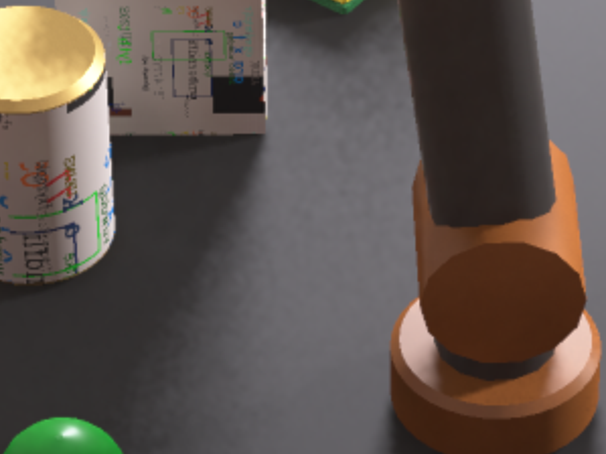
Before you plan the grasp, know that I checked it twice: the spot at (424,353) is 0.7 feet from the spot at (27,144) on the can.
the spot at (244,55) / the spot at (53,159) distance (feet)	0.5
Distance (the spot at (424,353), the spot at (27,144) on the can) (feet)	0.7
